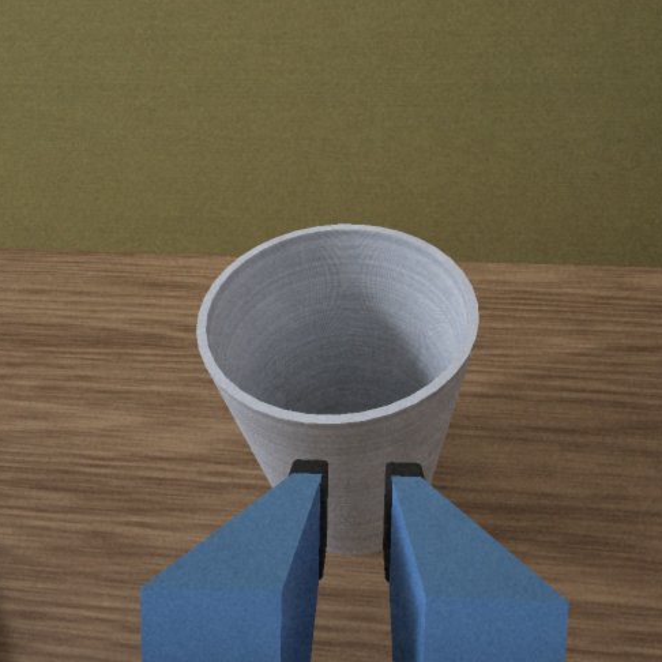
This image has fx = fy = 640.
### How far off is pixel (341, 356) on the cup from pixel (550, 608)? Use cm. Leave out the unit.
21.8

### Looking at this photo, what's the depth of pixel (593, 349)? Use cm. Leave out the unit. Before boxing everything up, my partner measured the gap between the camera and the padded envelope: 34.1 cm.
33.5

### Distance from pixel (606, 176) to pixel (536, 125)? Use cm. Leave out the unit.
9.1

